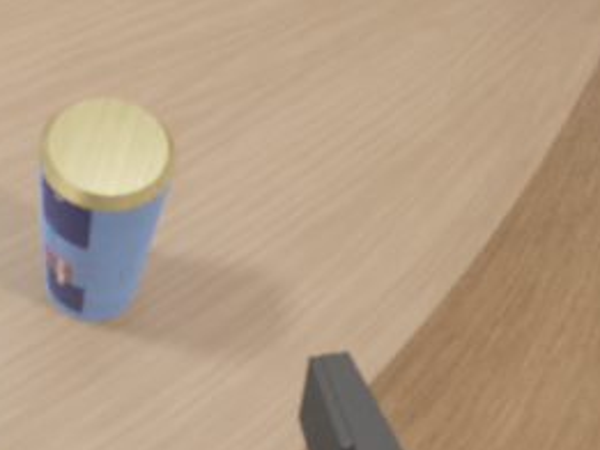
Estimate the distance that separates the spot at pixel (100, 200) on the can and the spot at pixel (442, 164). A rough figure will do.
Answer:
About 13 inches.
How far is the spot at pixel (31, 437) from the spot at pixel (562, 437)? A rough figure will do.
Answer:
About 50 inches.
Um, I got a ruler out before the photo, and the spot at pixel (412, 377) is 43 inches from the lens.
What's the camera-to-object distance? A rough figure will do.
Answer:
43 inches.
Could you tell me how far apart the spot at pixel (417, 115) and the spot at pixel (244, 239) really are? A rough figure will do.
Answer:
About 9 inches.
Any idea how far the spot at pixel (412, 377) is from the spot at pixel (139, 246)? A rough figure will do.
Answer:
About 38 inches.
